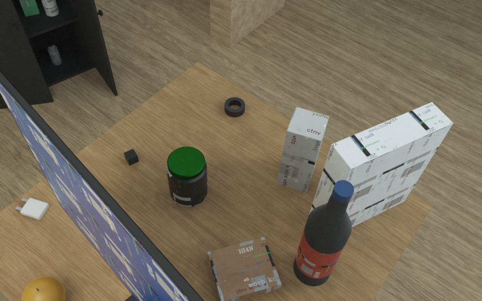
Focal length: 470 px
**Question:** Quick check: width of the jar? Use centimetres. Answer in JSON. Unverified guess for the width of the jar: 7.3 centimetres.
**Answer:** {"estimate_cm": 7.8}

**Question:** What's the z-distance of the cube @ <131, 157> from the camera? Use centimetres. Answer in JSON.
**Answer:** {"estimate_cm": 105.7}

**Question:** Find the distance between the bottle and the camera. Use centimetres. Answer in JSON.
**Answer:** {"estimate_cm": 76.3}

